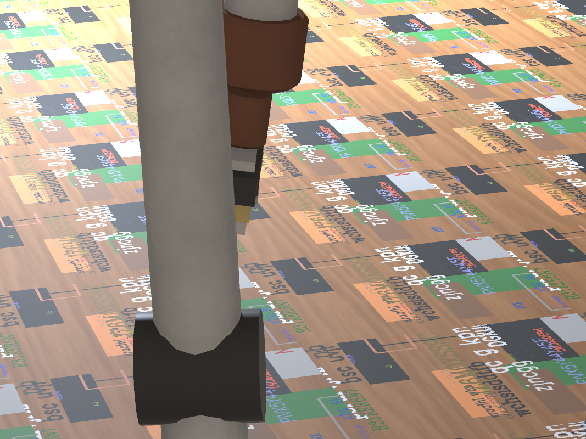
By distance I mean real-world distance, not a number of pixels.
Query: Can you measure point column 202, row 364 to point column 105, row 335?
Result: 0.51 m
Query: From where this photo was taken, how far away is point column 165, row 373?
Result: 1.31 m
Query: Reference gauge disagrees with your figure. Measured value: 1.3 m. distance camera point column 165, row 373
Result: 1.3 m
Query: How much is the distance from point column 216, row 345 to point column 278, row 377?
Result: 0.4 m
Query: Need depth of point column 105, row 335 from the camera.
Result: 1.8 m
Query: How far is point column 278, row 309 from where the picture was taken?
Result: 1.83 m
